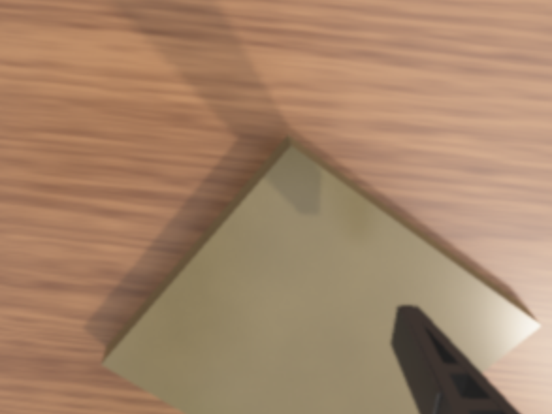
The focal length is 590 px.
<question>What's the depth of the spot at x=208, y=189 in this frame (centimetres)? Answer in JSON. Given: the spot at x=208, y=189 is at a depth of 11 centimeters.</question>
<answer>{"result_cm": 11}</answer>
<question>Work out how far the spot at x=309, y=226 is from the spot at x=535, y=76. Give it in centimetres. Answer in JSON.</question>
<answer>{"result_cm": 4.5}</answer>
